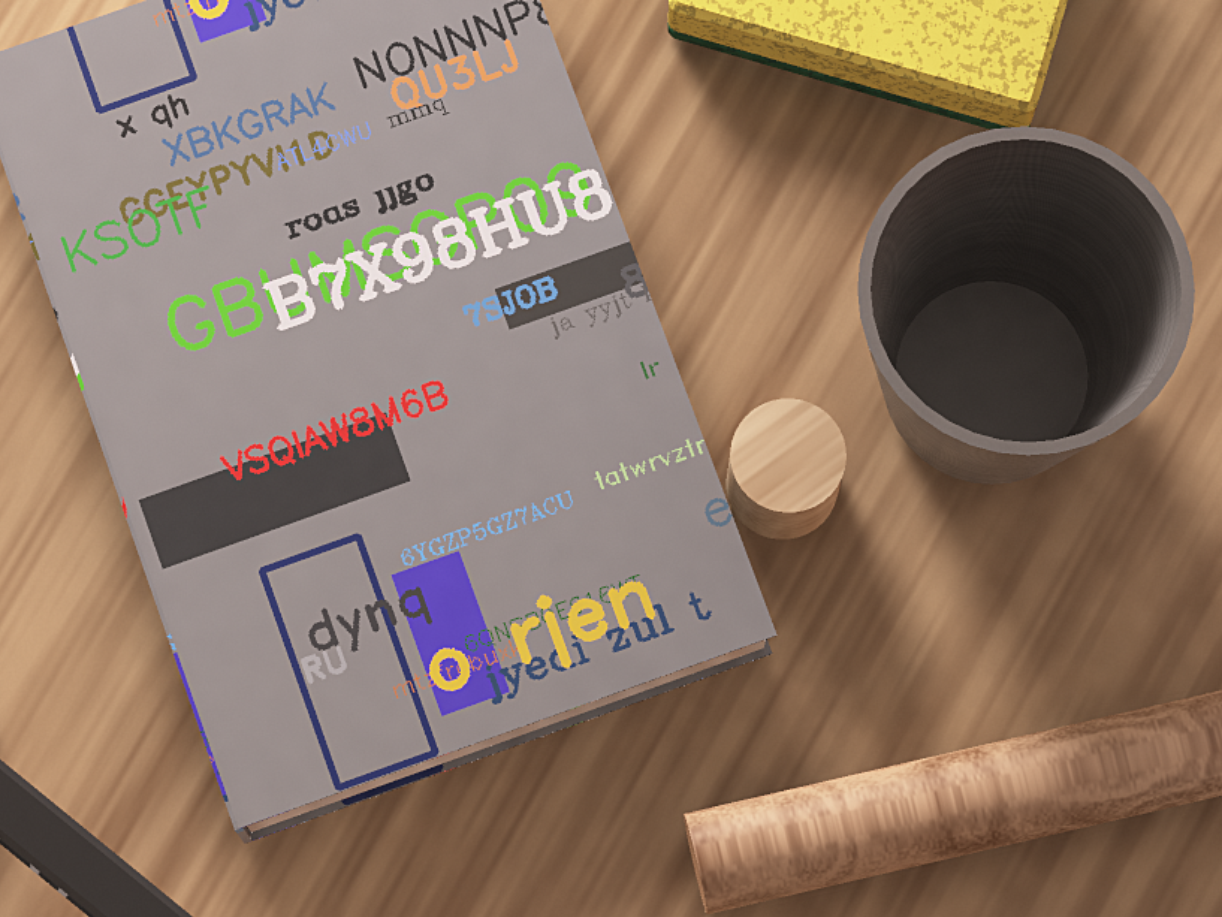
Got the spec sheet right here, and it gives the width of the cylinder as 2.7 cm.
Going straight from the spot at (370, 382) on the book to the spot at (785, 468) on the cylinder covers 10.4 cm.
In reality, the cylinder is 2.7 cm wide.
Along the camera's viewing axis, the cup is 114.9 cm out.
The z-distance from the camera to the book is 111.8 cm.
